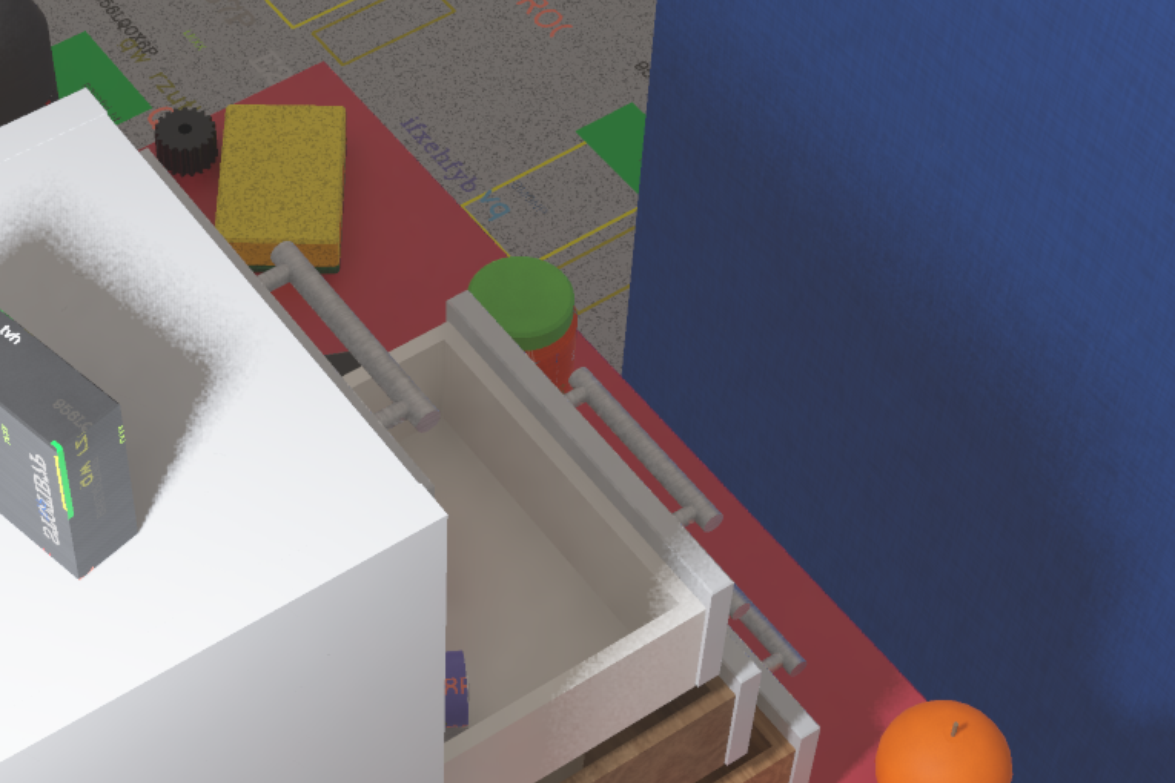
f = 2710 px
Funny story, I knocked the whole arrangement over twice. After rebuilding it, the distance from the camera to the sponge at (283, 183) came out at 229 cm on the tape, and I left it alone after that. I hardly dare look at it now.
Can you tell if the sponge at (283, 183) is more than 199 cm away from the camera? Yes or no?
Yes.
